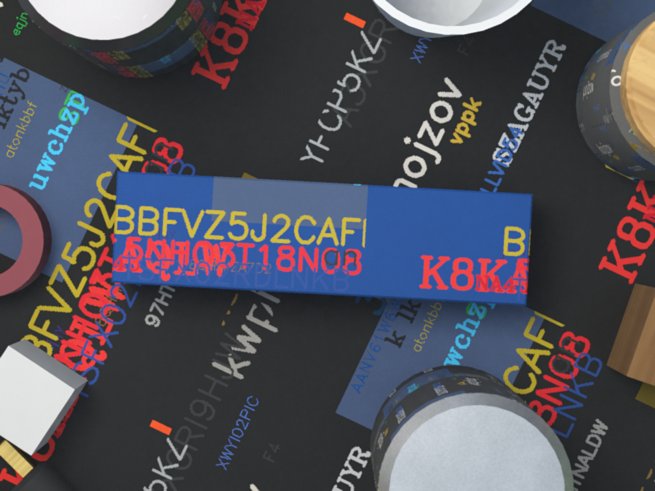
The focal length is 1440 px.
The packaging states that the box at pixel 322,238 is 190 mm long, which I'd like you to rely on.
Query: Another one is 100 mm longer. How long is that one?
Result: 290 mm
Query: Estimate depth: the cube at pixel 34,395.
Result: 665 mm
